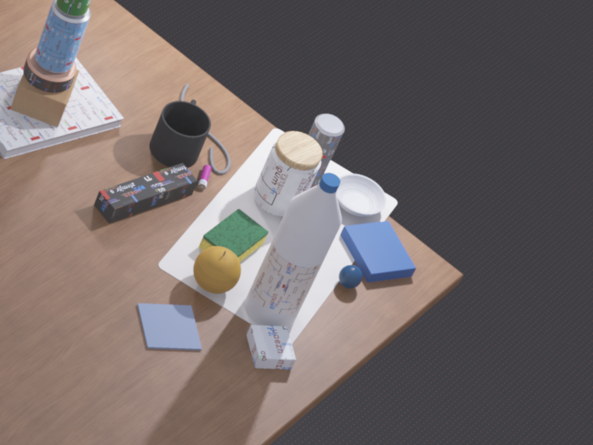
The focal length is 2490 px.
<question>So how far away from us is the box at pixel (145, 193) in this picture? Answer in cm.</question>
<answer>410 cm</answer>
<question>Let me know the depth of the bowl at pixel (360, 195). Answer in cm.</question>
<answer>431 cm</answer>
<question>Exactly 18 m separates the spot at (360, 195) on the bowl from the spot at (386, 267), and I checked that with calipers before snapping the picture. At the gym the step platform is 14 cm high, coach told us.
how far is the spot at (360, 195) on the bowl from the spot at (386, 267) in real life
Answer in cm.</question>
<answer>I think there's been a mix-up: it looks like 18 cm, not 18 m.</answer>
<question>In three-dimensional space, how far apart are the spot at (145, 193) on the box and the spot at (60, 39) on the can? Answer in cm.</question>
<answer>29 cm</answer>
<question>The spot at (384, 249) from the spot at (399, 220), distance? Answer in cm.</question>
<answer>128 cm</answer>
